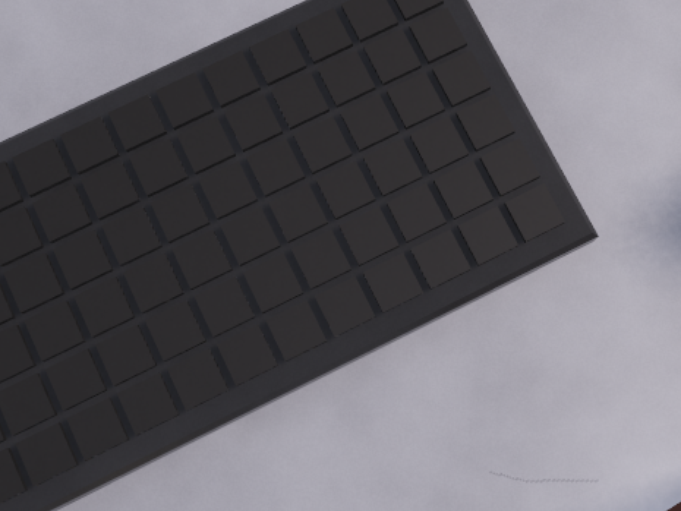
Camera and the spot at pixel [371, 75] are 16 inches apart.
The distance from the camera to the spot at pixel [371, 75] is 16 inches.
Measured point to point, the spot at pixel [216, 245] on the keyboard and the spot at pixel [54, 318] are 2.5 inches apart.
